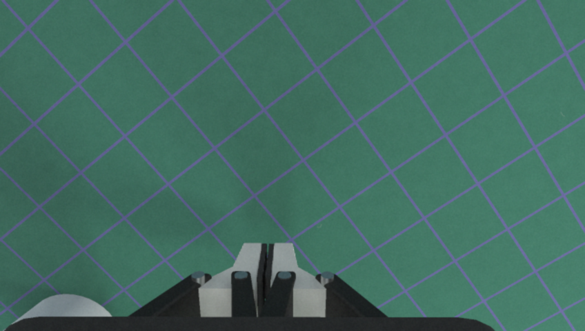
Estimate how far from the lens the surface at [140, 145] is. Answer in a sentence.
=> Measured from the camera, the surface at [140, 145] is 16 centimeters away.
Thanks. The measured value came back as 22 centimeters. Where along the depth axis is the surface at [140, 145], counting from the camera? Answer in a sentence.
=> The depth of the surface at [140, 145] is 22 centimeters.
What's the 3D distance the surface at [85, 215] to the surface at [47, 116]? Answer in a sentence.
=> In the real scene, the surface at [85, 215] and the surface at [47, 116] are separated by 6.4 centimeters, point to point.
